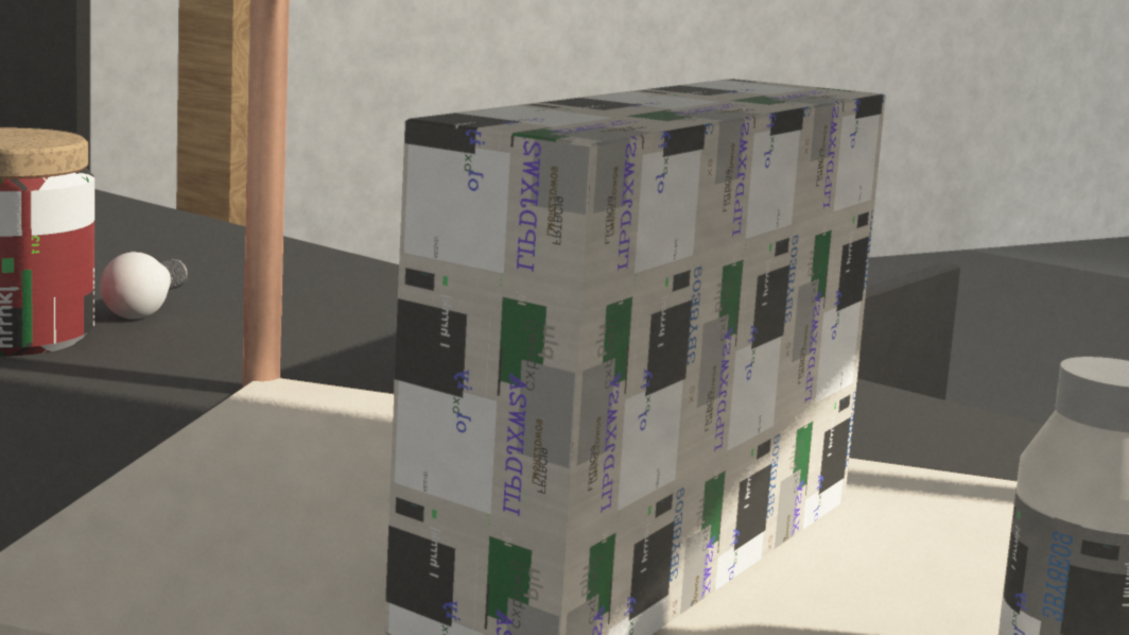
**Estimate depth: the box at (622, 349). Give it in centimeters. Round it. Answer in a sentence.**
The z-distance from the camera to the box at (622, 349) is 42 centimeters.

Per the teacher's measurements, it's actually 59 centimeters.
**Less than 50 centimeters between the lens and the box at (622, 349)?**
no

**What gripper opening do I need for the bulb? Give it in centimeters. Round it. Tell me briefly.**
For the bulb, the width is 5 centimeters.

